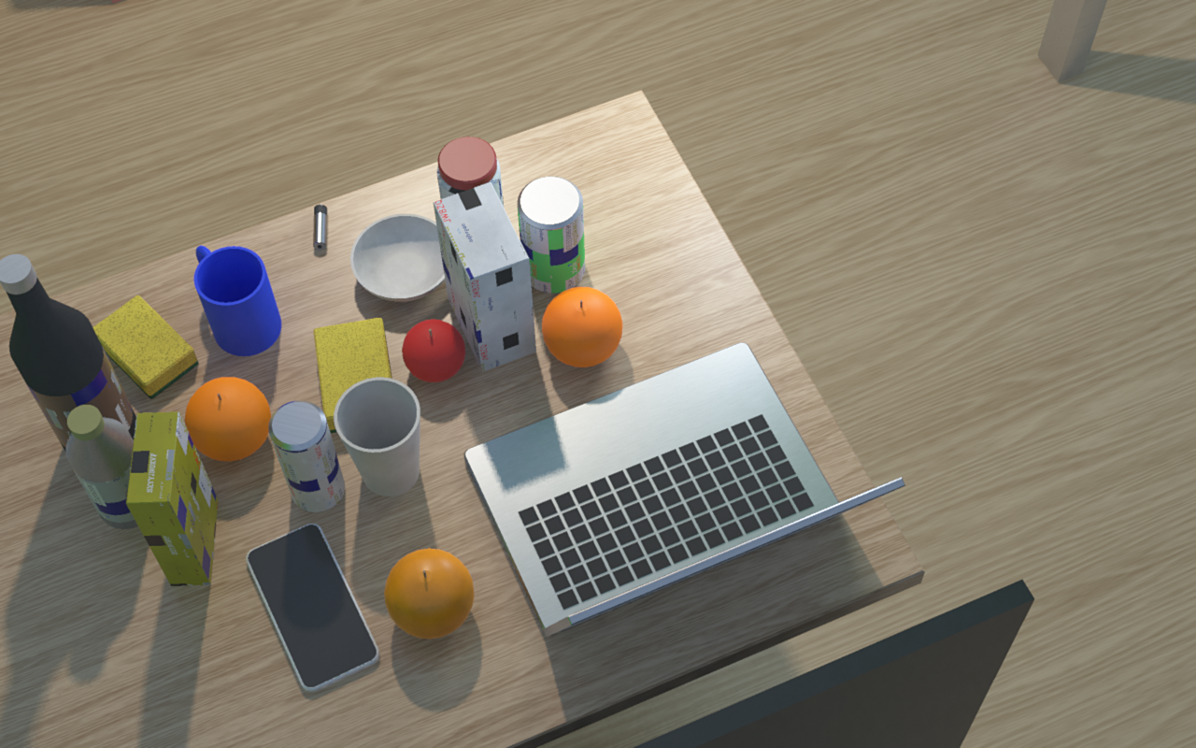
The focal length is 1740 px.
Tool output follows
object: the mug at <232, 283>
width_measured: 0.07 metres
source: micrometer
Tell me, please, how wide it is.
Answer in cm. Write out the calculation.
Physical size ≈ 7.0 cm, as given
There's nothing to calculate: the width is 7.0 cm.
